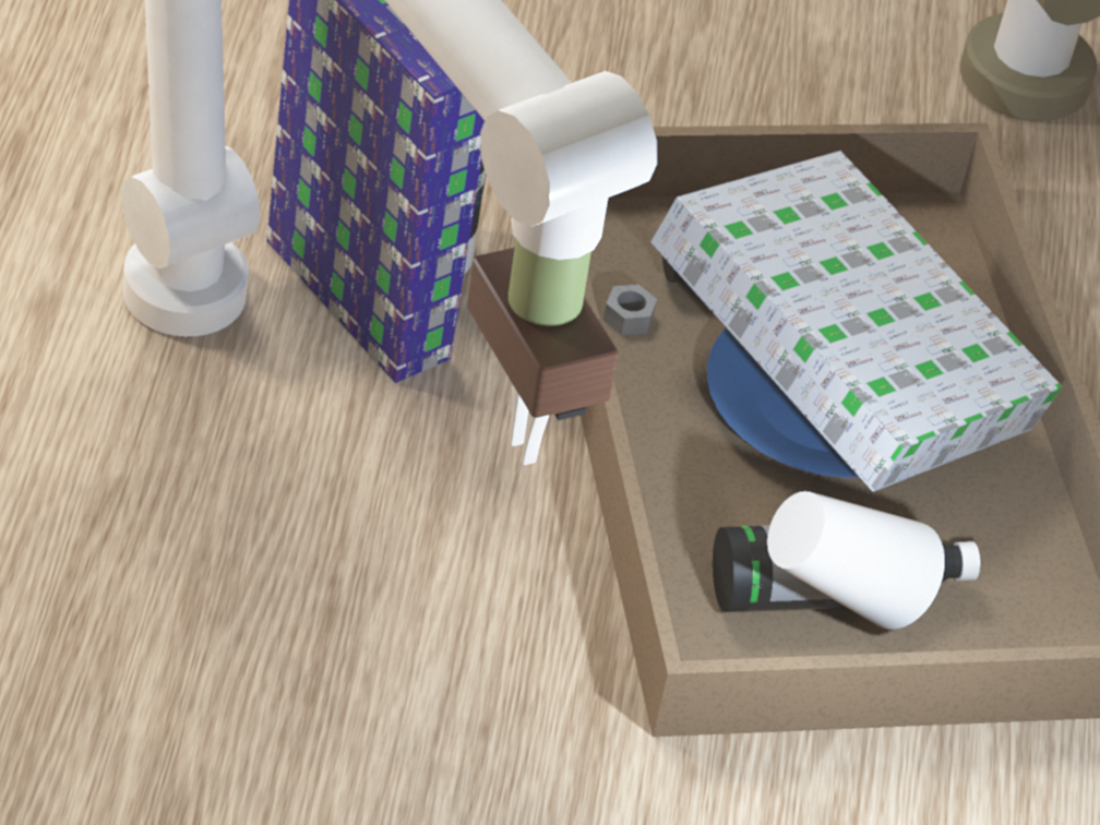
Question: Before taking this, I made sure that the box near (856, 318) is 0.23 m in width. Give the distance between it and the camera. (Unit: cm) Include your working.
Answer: True size = 23.0 cm (from the question)
Edge pixels: (727, 183), (977, 450)
Size in pixels = √((977 − 727)² + (450 − 183)²) = 366 px
Focal length ≈ 3260 px
Distance from the camera = focal length × true size ÷ size in pixels = 3260 × 23.0 ÷ 366 = 204.9 cm
